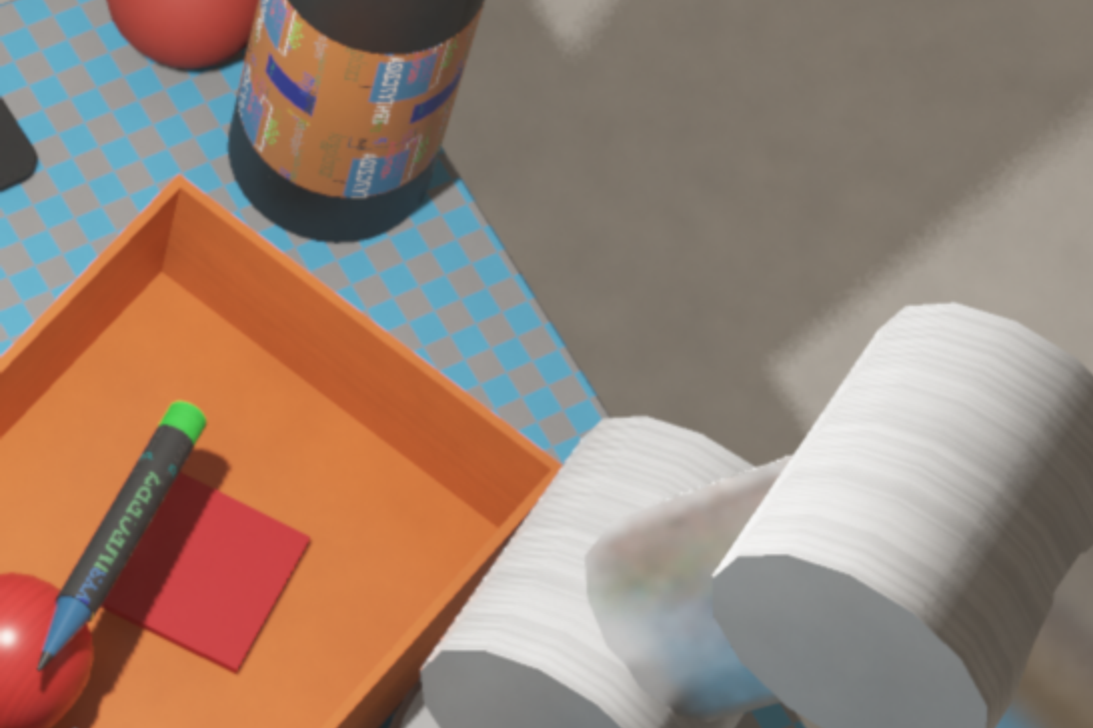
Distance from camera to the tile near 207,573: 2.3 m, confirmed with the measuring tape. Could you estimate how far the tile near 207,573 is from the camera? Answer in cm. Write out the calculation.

Depth ≈ 230.0 cm (as stated)
Answer: 230.0 cm
